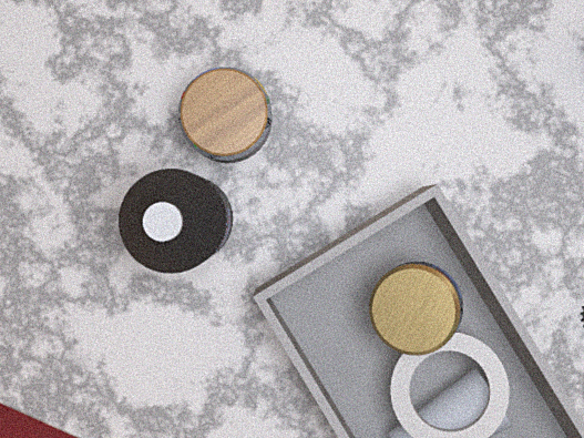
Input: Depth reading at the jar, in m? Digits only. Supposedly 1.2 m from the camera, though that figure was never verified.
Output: 1.187
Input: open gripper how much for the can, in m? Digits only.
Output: 0.083
